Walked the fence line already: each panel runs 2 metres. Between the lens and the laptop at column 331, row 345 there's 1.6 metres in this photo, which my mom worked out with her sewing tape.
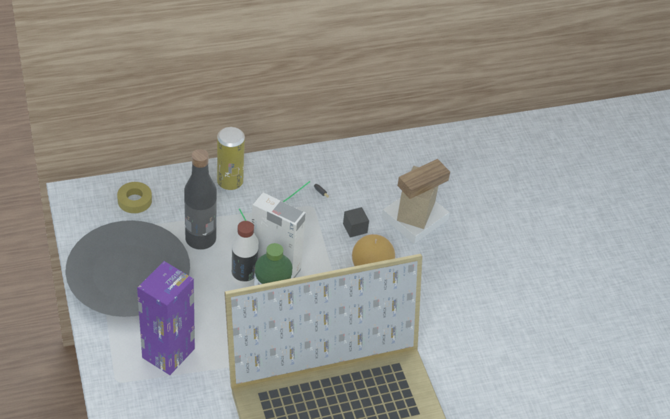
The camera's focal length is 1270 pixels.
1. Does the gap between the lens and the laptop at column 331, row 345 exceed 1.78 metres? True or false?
false
